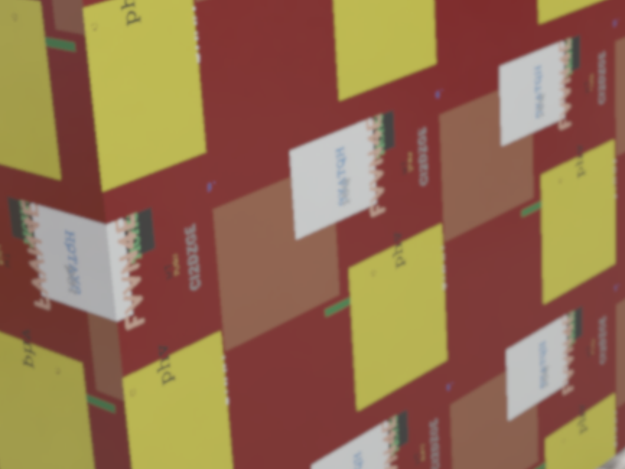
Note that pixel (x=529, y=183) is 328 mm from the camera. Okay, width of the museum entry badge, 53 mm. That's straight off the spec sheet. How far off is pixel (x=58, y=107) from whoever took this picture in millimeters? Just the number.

246

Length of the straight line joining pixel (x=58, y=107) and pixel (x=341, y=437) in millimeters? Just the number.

87

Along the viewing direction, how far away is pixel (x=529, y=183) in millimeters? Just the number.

328

